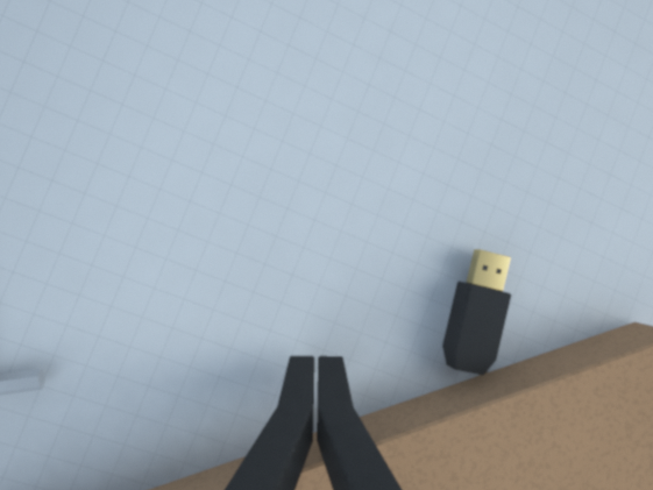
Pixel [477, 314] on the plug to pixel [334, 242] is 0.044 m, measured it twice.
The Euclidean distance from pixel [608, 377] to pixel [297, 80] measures 0.115 m.
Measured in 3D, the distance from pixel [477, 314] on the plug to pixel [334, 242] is 0.044 m.
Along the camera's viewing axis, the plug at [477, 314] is 0.148 m out.
